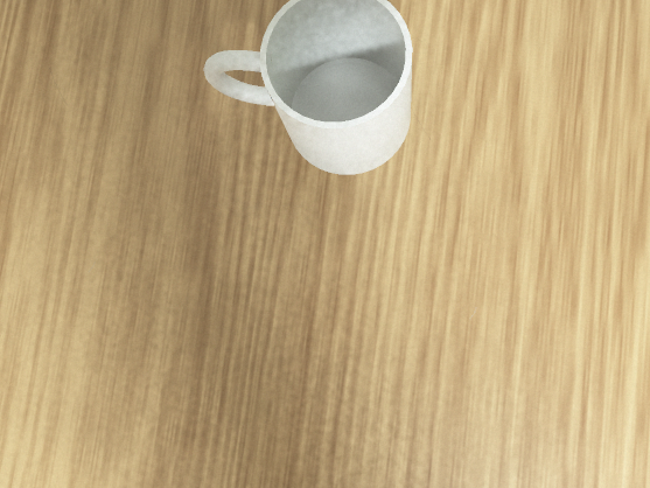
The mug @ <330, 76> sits 44 cm from the camera.
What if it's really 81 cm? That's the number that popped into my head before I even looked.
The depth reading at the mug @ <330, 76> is 44 cm.
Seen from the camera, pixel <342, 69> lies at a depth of 44 cm.
